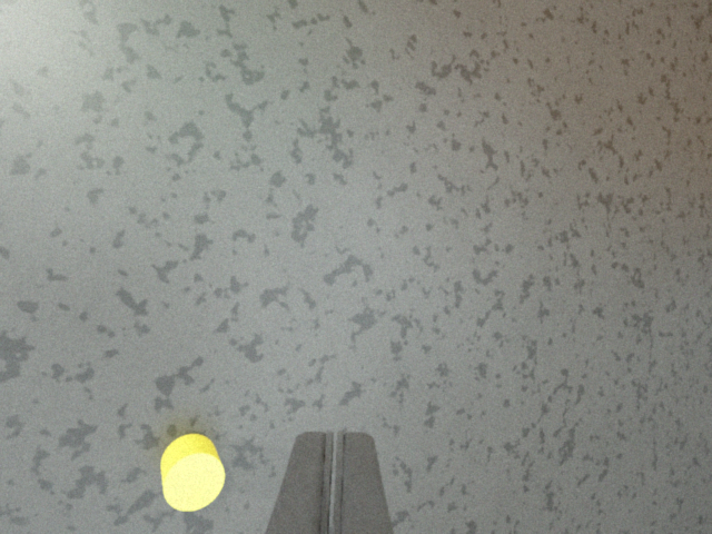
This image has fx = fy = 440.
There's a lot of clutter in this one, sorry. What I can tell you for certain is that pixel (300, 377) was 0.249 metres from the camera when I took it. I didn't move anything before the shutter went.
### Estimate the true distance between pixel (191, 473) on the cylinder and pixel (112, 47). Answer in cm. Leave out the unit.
20.1

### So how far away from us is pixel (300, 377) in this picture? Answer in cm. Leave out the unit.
24.9

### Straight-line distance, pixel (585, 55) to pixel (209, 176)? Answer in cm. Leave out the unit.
31.2

